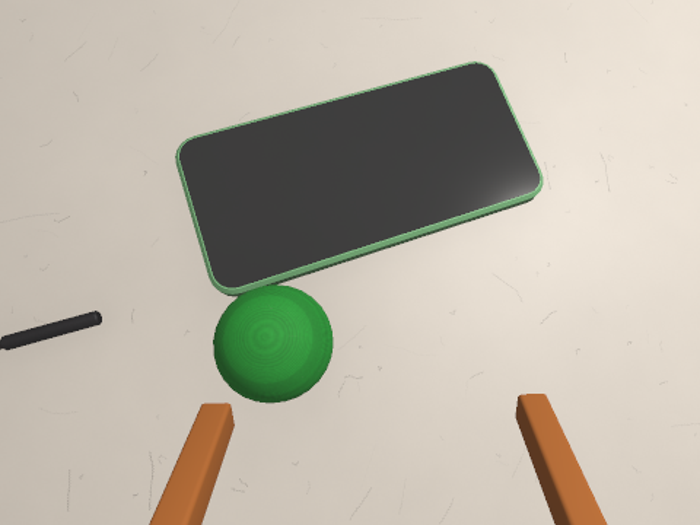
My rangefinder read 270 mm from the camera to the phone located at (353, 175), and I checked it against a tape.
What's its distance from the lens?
270 mm
